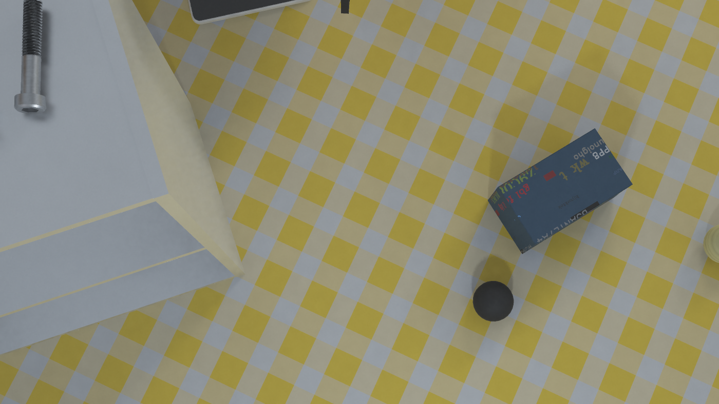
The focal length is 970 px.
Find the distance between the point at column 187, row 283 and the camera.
about 103.1 cm

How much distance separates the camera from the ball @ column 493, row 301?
about 99.9 cm

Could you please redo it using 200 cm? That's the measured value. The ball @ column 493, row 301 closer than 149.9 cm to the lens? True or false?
false

